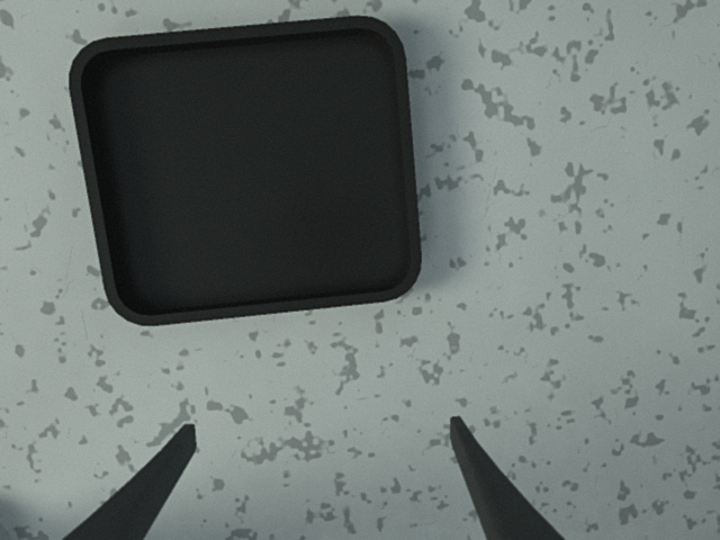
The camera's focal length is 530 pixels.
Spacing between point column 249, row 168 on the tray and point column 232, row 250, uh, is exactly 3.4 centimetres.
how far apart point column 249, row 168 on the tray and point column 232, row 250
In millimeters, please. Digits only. 34
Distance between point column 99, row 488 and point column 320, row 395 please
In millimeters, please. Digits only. 105
